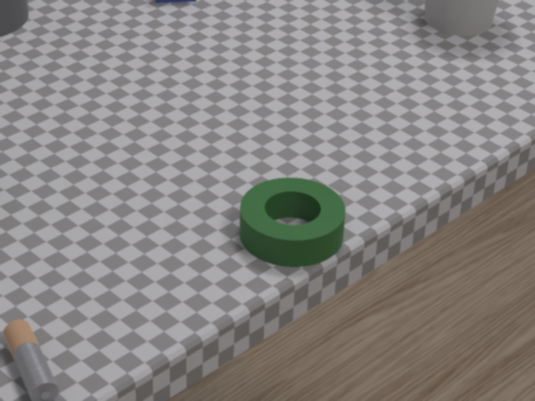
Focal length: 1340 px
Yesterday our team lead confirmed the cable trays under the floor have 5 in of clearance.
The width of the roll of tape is 2.3 in.
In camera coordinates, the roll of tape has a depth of 29 in.
